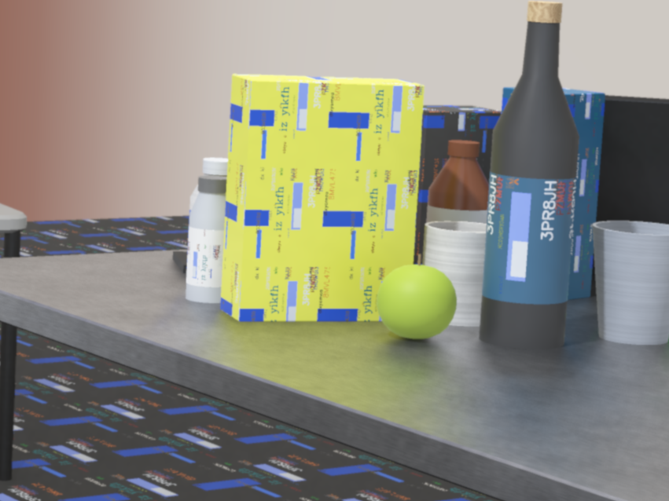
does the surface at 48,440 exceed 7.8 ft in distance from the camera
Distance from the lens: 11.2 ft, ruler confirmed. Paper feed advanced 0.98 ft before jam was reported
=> Yes.
